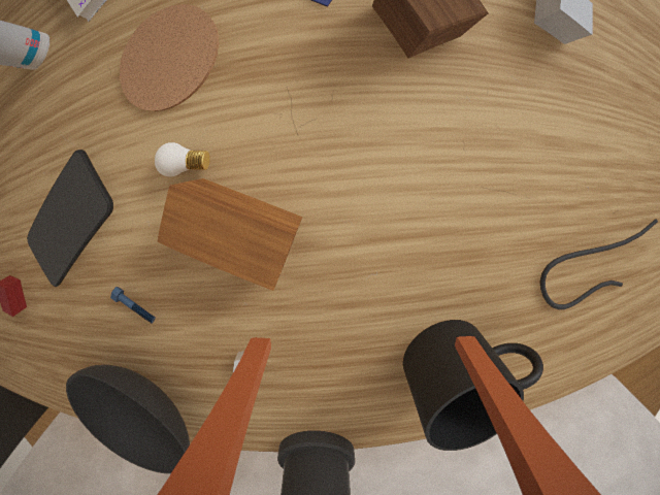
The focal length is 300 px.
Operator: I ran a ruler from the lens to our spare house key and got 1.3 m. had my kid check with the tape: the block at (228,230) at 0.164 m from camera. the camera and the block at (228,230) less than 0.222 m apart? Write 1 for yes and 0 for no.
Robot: 1
